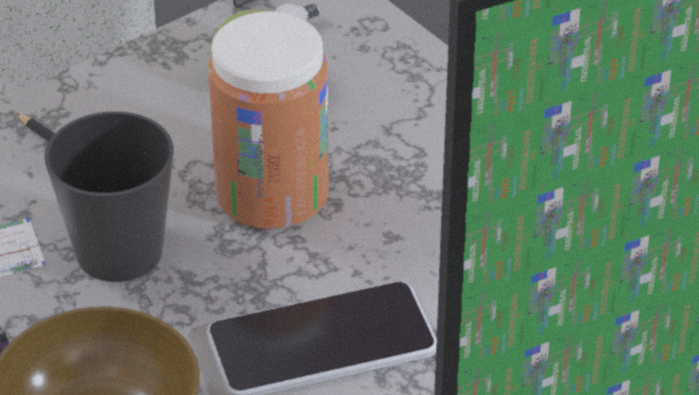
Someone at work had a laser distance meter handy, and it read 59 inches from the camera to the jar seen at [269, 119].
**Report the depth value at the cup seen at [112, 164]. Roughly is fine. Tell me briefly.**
61 inches.

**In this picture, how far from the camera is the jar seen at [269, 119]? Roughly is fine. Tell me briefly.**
Depth: 59 inches.

